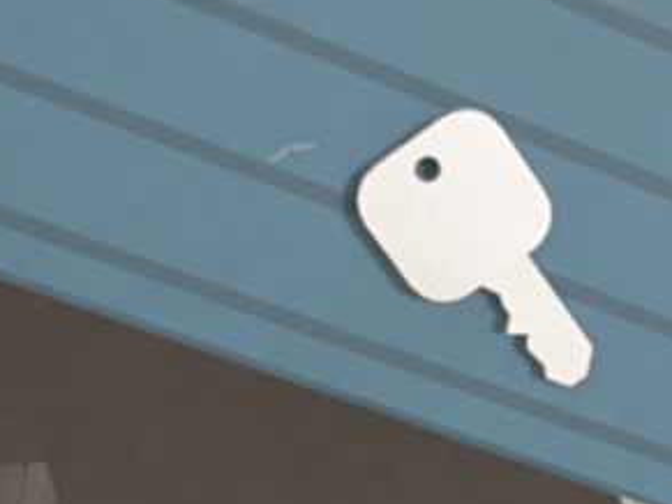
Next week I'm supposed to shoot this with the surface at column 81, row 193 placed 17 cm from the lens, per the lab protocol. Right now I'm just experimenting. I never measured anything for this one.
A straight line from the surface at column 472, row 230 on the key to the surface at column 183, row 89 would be 4 cm long.
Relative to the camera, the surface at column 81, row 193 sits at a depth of 20 cm.
